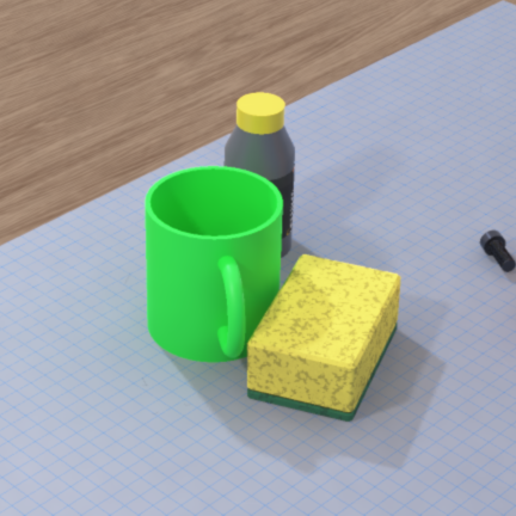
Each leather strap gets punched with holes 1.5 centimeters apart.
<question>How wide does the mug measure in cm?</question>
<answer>around 7.9 centimeters</answer>
